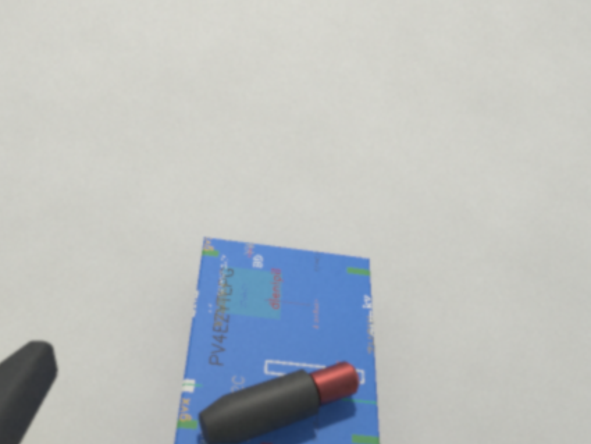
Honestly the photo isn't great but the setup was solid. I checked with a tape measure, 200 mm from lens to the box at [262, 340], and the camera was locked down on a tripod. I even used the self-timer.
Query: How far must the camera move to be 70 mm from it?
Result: 130 mm.
